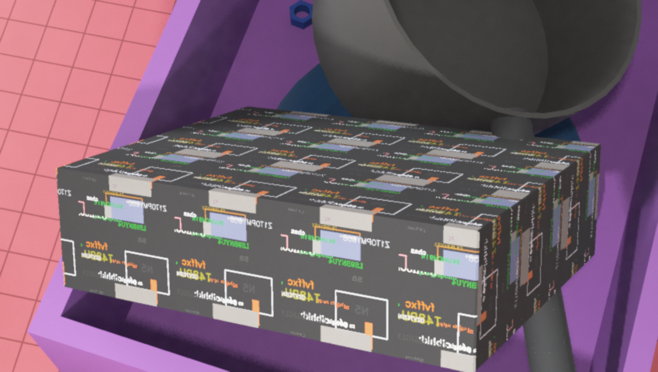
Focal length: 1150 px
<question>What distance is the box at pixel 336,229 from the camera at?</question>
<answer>48.4 cm</answer>
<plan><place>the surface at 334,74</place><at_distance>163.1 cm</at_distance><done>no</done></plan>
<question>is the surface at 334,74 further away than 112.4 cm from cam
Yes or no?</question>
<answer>No</answer>
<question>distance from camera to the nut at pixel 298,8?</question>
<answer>78.6 cm</answer>
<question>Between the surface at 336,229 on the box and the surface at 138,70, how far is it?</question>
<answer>33.3 cm</answer>
